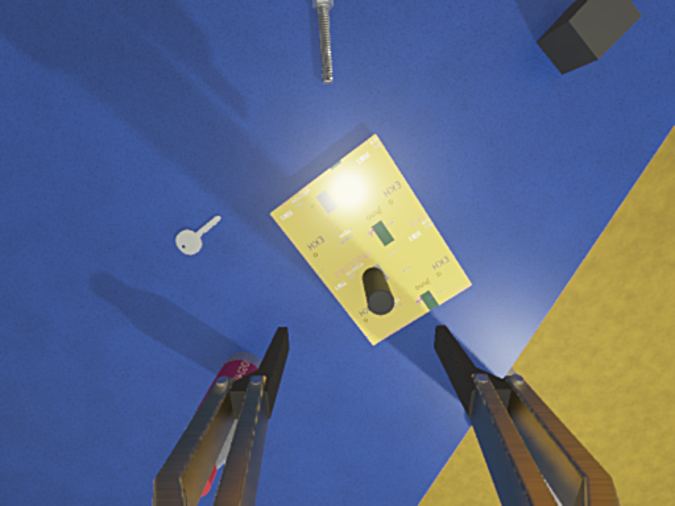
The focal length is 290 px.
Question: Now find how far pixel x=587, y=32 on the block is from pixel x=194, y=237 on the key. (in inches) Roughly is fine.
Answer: 15 in

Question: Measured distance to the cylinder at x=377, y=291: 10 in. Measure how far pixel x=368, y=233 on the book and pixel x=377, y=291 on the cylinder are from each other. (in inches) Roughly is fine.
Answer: 3 in

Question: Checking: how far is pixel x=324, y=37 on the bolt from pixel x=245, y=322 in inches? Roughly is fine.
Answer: 12 in

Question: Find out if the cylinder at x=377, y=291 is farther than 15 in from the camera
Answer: No

